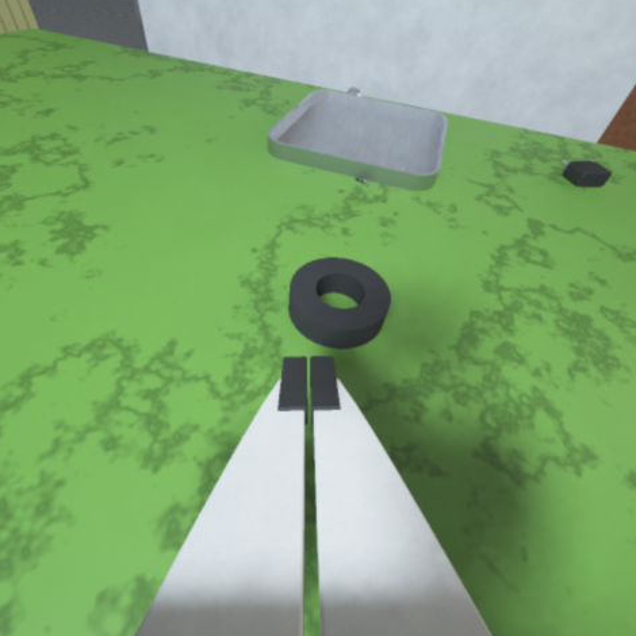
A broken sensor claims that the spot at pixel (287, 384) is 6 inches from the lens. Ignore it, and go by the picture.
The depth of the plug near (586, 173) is 15.3 inches.
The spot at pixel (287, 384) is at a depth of 5 inches.
